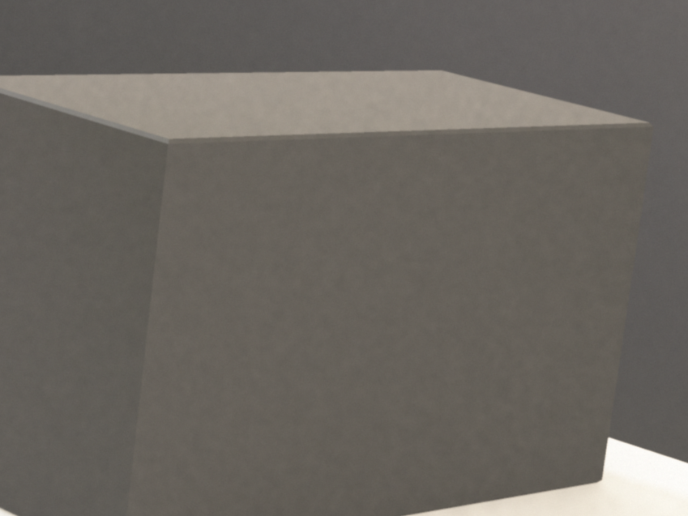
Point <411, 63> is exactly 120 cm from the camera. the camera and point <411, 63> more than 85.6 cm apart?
Yes
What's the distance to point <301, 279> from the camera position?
Roughly 71.9 cm
